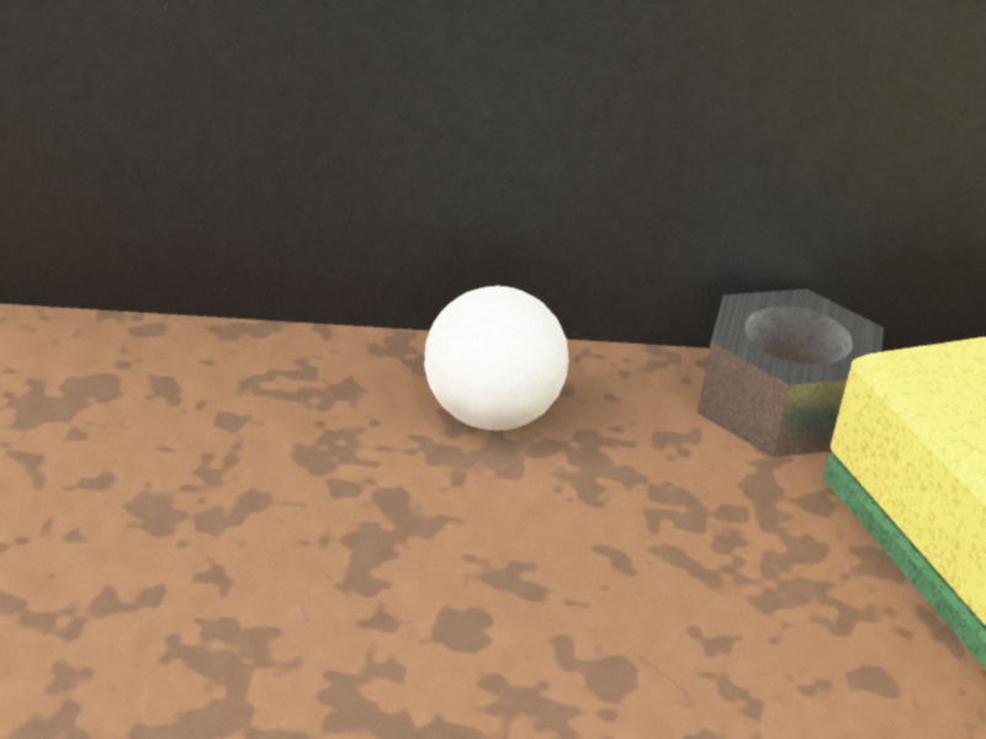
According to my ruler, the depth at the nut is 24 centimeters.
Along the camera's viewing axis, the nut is 24 centimeters out.
